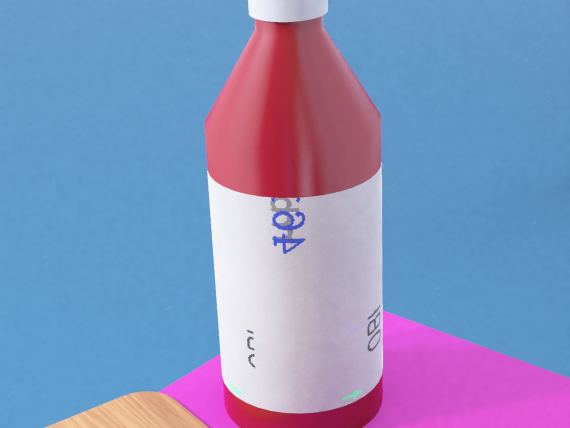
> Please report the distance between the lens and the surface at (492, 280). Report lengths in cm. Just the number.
209.2
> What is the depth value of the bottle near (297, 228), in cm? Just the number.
44.3
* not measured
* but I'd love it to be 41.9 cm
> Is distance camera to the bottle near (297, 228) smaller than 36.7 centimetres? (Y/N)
N
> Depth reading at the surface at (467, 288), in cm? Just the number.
206.6
